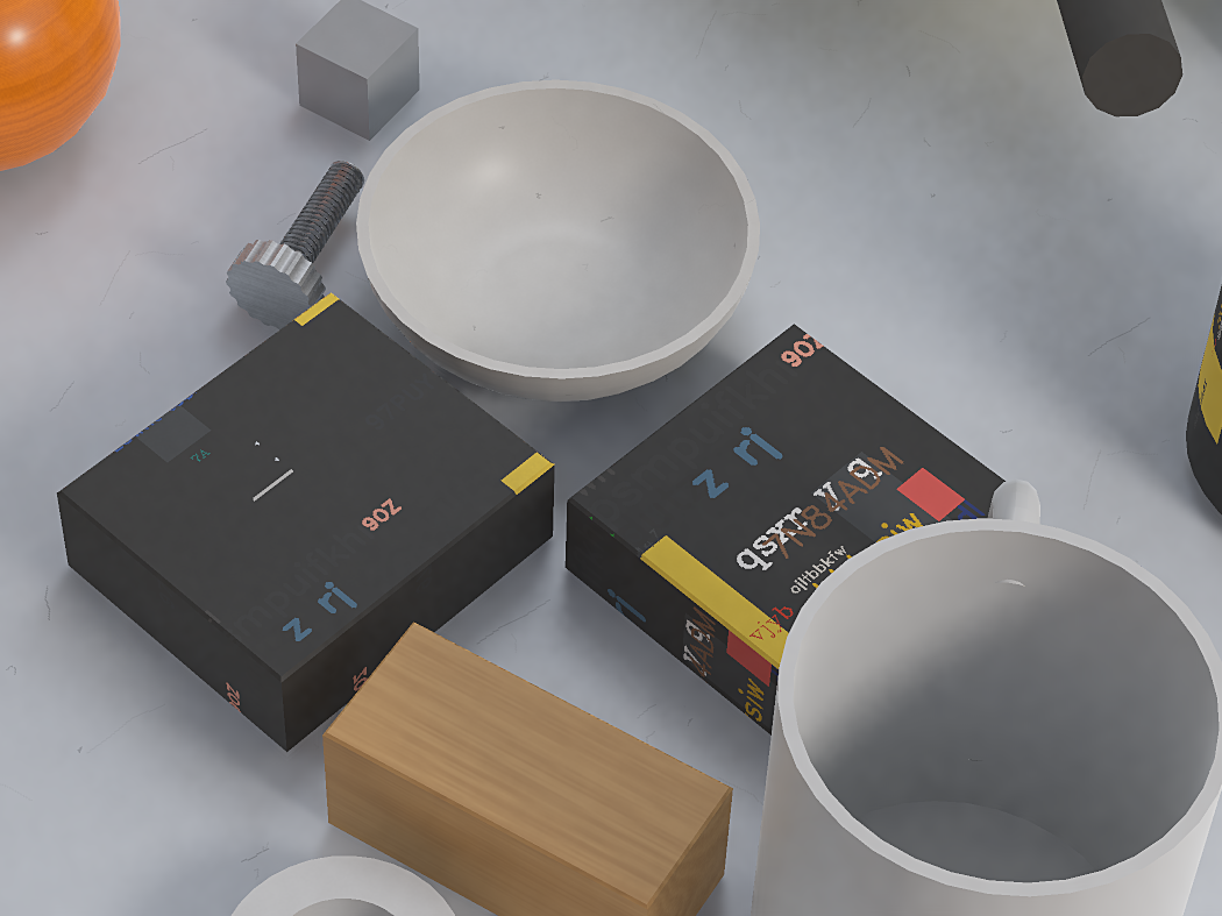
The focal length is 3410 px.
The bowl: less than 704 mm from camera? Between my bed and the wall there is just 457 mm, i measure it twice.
No.

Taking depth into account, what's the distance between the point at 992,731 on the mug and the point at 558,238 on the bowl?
Approximately 199 mm.

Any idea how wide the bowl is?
Approximately 99 mm.

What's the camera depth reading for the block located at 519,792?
Approximately 735 mm.

